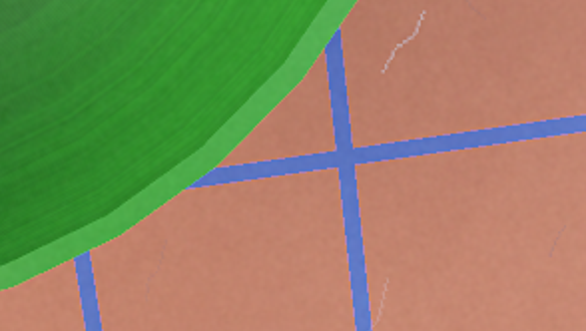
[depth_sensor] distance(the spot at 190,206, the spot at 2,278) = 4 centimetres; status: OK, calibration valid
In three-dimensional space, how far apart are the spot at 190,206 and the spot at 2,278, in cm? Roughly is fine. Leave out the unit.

4

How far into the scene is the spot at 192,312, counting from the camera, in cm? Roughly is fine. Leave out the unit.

11

